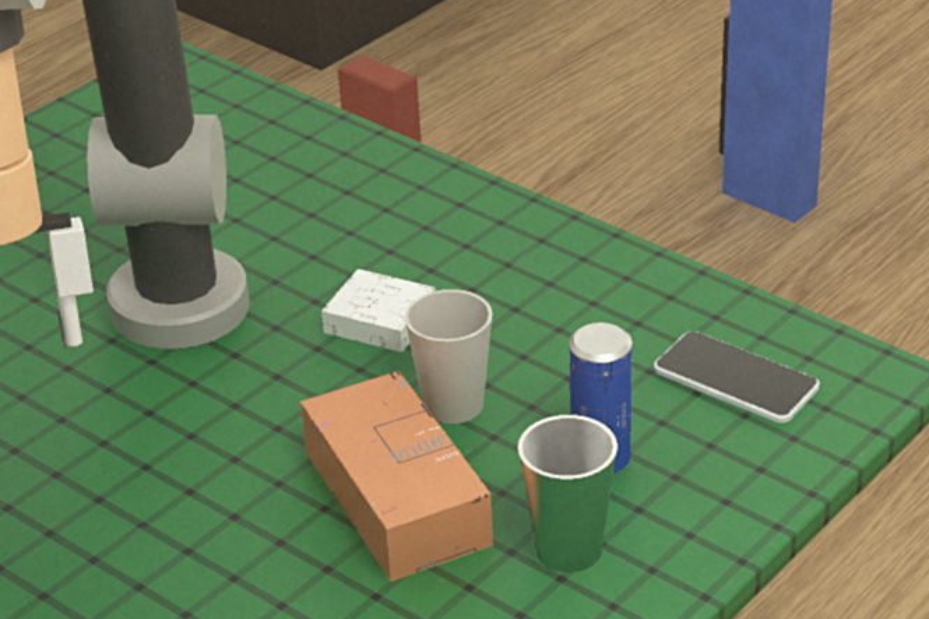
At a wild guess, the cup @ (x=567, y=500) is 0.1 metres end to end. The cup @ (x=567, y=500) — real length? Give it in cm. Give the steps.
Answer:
Depth ≈ 171.5 cm
Opposite edges: (562, 417), (587, 568)
Apparent size = √((587 − 562)² + (568 − 417)²) = 153 px
Focal length ≈ 2080 px
True size = depth × apparent size / focal length = 171.5 × 153 / 2080 = 12.6 cm
